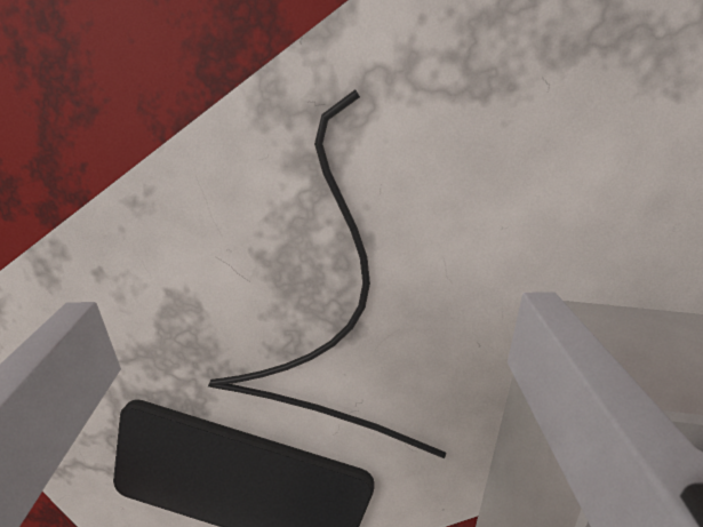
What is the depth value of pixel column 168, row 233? 21.8 centimetres.
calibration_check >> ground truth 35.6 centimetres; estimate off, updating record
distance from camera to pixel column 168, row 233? 35.6 centimetres.
